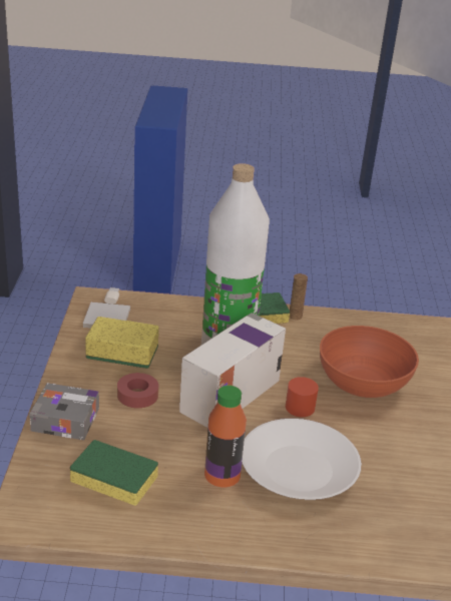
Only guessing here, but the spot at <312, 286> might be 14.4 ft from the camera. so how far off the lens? Its depth is about 10.8 ft.
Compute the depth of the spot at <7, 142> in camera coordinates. Looks like 9.6 ft.
